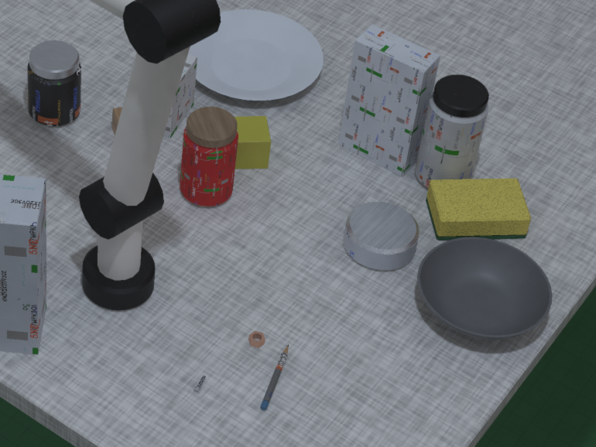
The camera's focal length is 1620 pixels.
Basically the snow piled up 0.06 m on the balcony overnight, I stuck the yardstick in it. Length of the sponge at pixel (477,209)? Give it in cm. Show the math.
Distance ≈ 191.3 cm
Edges: (428, 210), (527, 208)
Size in the image = sqrt((527 - 428)^2 + (210 - 208)^2) = 99 px
Real size = distance * size in the image / focal length = 191.3 * 99 / 1620 = 11.7 cm
